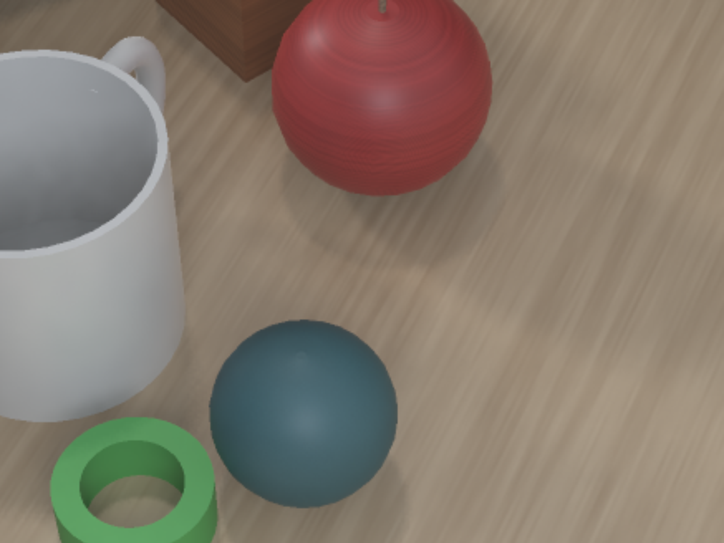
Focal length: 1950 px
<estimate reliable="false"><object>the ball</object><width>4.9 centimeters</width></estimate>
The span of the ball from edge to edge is 5.5 centimeters.
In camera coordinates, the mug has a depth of 66.2 centimeters.
